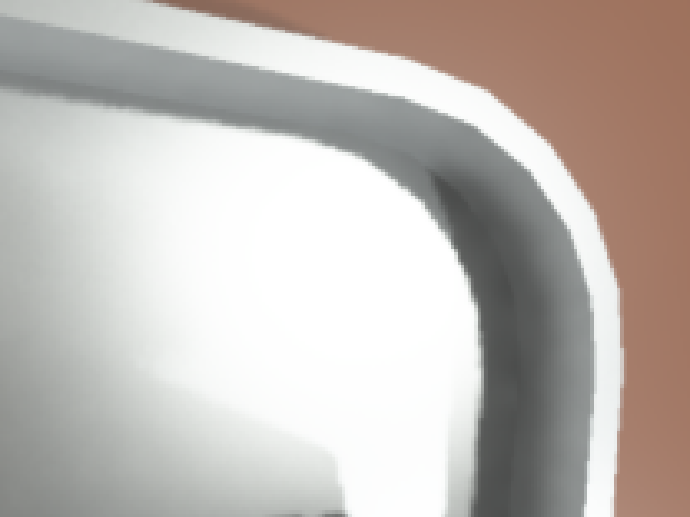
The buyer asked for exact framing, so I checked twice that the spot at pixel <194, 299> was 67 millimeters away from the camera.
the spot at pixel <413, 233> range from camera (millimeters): 75
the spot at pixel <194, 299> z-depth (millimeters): 67
